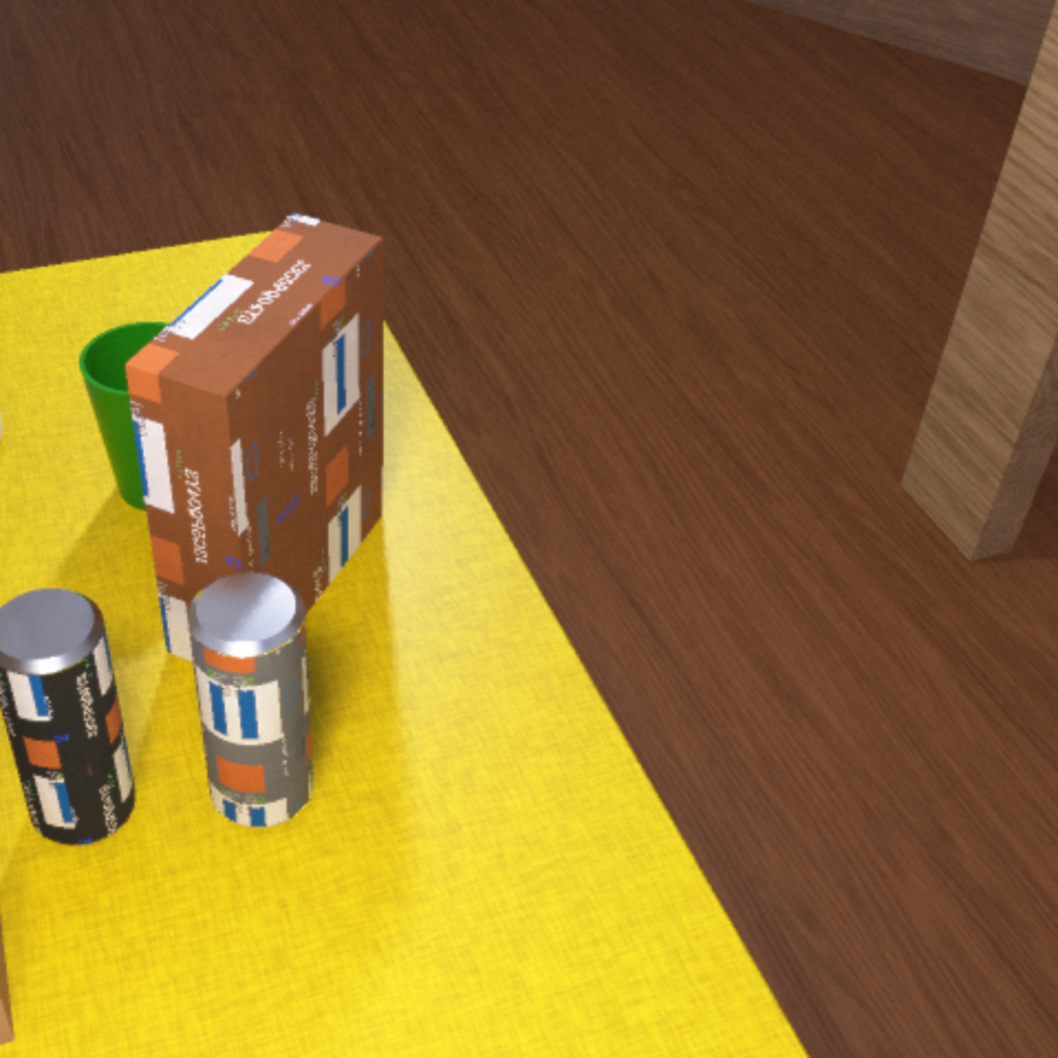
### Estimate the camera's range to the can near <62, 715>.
It's about 25.2 inches away.

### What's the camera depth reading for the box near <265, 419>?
The camera is 27.7 inches from the box near <265, 419>.

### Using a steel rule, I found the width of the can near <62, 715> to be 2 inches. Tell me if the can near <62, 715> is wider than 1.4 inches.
Yes.

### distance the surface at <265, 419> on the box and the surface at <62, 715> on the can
I get 6.9 inches.

